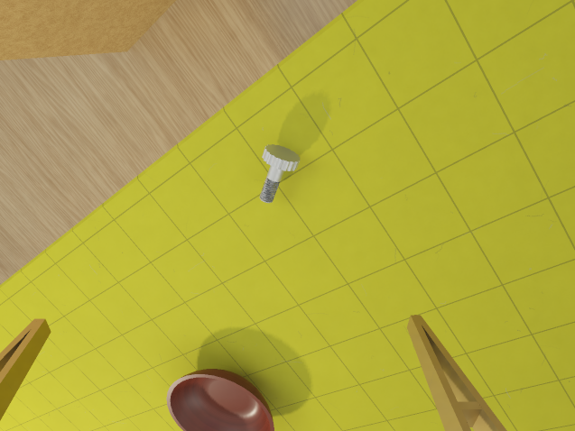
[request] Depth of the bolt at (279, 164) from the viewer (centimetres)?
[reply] 18.7
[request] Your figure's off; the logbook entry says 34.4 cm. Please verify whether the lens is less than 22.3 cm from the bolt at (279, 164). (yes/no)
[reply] no
